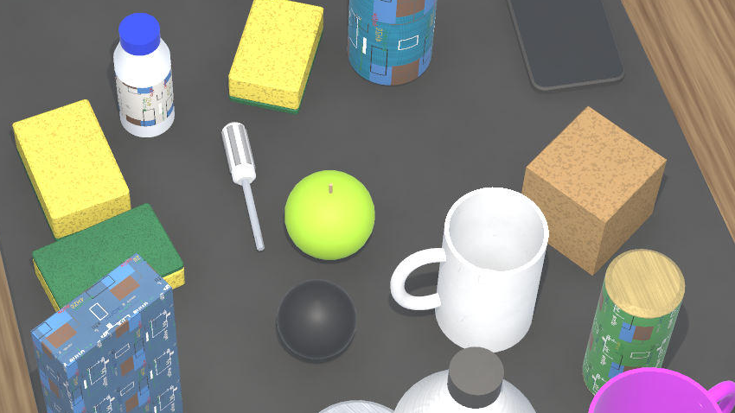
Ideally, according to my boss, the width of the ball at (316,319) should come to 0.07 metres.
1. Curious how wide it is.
roughly 0.06 metres
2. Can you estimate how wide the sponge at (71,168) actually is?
It measures about 0.06 metres.
